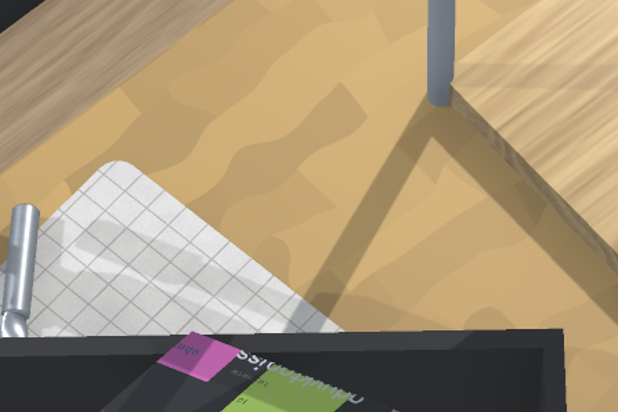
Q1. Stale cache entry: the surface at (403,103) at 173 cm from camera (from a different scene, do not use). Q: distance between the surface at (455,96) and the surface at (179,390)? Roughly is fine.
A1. 27 cm

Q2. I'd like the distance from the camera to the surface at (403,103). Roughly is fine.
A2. 206 cm

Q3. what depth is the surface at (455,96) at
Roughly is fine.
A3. 205 cm

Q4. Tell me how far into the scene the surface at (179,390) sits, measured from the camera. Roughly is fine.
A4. 183 cm

